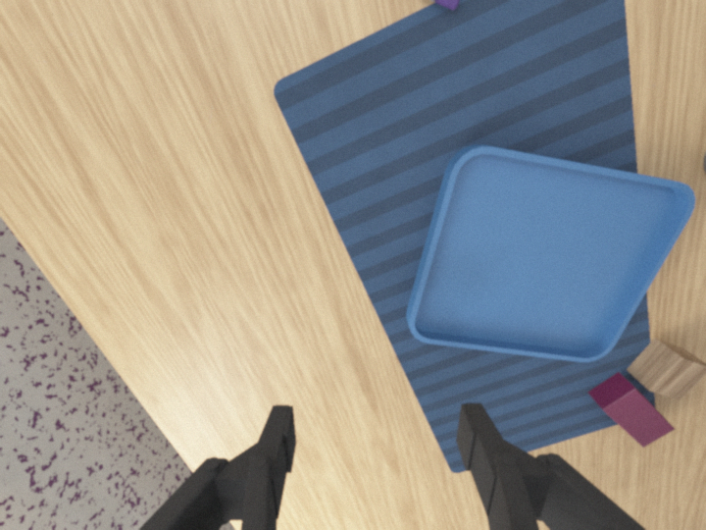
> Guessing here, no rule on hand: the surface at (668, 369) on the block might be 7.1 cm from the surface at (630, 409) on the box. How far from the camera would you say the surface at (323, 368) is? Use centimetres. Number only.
30.6
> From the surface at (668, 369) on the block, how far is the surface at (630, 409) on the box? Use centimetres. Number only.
5
